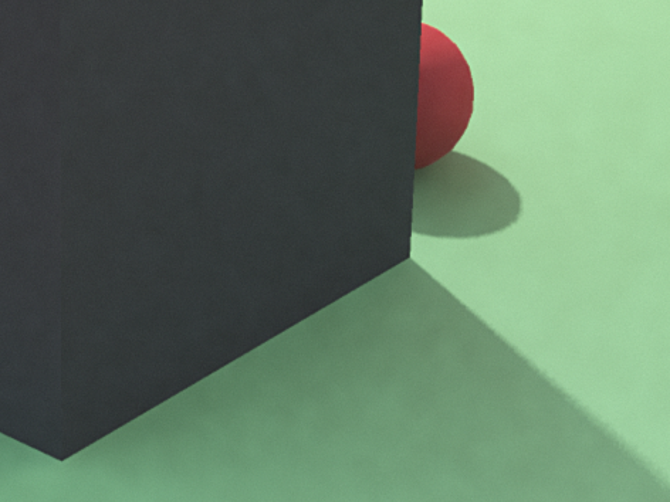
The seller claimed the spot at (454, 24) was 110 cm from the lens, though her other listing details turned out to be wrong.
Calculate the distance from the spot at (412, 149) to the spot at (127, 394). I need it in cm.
16.8 cm

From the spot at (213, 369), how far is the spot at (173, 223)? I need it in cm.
7.2 cm

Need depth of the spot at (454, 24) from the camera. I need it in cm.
145.9 cm

